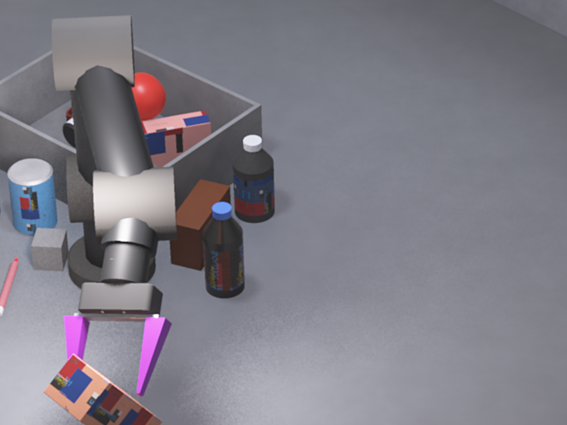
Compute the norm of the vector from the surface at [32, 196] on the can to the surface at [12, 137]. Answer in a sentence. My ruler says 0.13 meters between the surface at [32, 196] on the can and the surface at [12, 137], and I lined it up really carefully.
A straight line from the surface at [32, 196] on the can to the surface at [12, 137] would be 0.13 meters long.
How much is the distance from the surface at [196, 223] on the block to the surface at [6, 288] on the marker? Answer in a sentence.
The 3D distance between the surface at [196, 223] on the block and the surface at [6, 288] on the marker comes to 0.24 meters.
